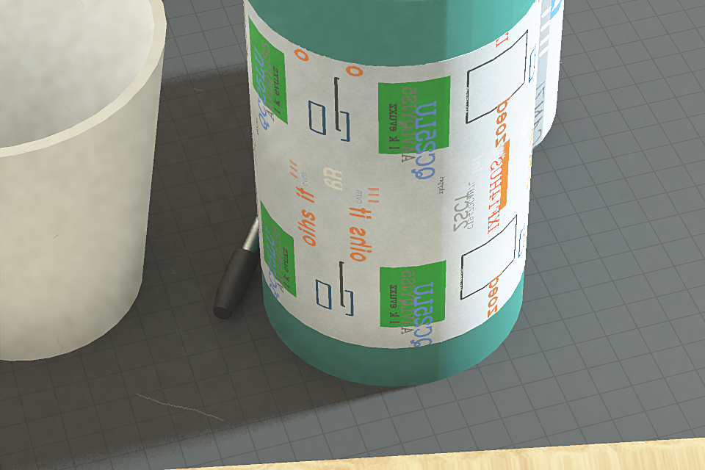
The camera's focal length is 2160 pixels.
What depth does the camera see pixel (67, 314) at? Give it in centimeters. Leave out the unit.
54.6
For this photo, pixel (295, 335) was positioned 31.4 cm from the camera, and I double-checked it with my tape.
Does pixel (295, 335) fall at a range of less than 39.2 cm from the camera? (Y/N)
Y
